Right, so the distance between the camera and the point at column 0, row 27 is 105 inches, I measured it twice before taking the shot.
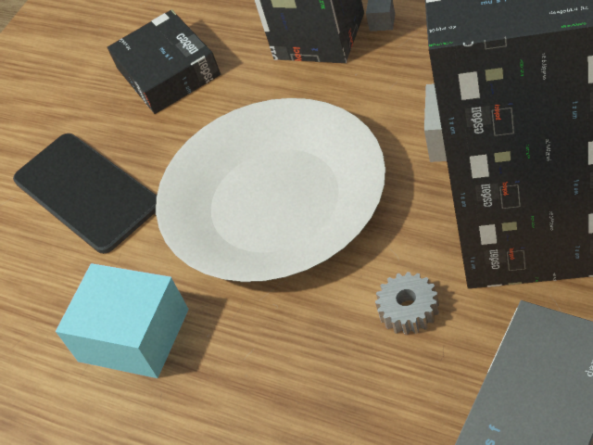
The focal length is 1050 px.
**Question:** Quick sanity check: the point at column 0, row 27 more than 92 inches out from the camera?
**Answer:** yep

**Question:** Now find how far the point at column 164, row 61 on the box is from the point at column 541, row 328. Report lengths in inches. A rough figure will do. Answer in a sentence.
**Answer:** The distance from the point at column 164, row 61 on the box to the point at column 541, row 328 is 22 inches.

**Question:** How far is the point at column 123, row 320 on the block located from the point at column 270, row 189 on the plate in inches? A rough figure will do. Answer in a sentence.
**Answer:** Going straight from the point at column 123, row 320 on the block to the point at column 270, row 189 on the plate covers 8 inches.

